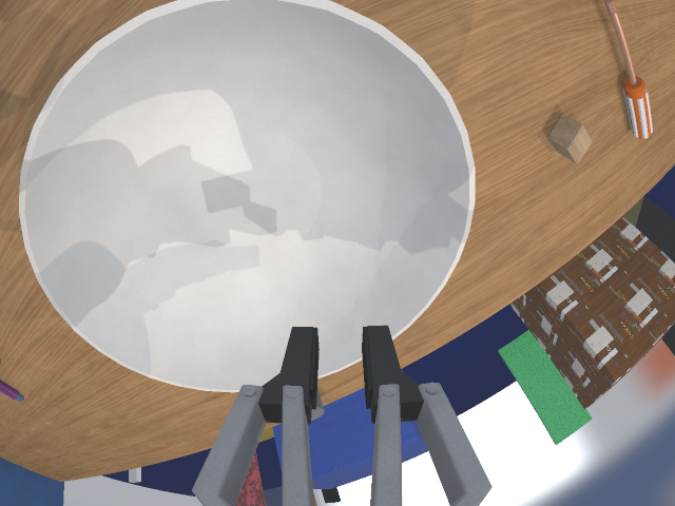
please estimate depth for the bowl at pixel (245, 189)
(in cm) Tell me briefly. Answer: Somewhere near 15.2 centimetres.
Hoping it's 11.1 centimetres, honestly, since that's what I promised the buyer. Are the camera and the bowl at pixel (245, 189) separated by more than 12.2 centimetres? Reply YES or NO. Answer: YES
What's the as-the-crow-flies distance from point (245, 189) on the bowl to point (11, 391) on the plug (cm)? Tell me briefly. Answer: 36.7 centimetres
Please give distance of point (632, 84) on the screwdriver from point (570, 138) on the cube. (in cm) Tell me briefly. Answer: Just about 10.8 centimetres.
